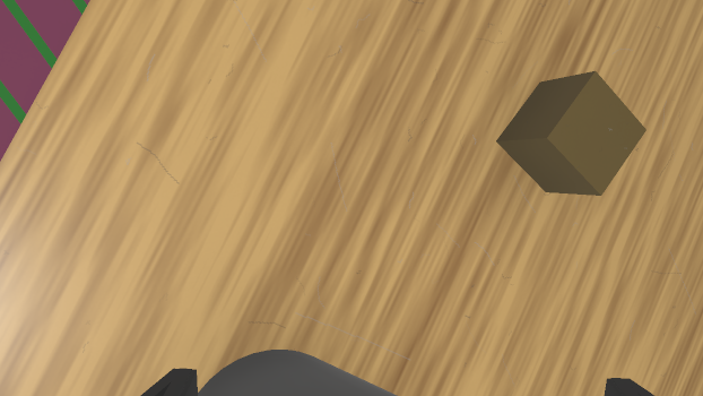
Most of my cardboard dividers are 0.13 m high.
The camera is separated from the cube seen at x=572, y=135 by 0.205 m.
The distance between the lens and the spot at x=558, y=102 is 0.212 m.
